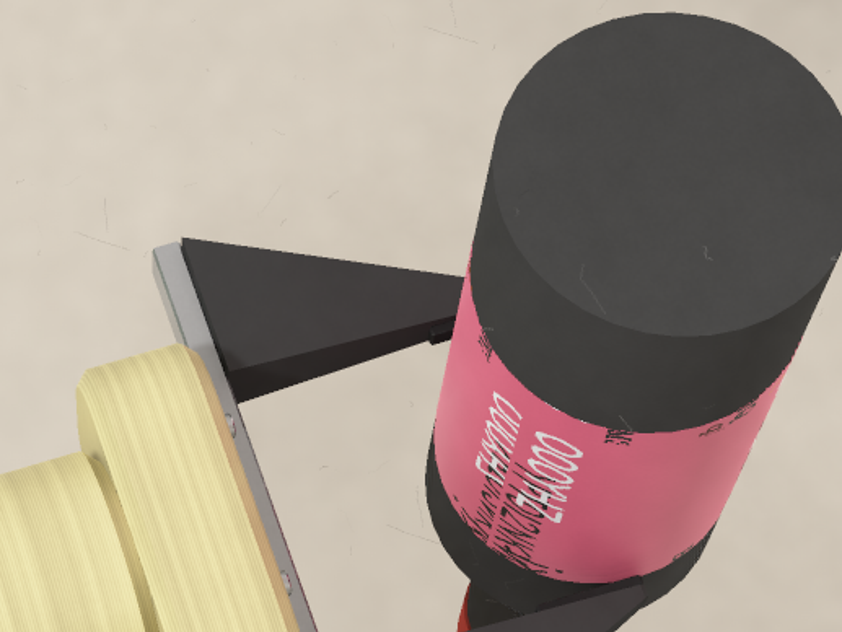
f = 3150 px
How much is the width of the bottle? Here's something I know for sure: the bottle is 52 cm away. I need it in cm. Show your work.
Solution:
Distance ≈ 52.0 cm (as stated)
Endpoints: (461, 298), (788, 369)
Span in the image = √((788 - 461)² + (369 - 298)²) = 335 px
Physical span = distance × span in the image / focal length = 52.0 × 335 / 3150 = 5.5 cm
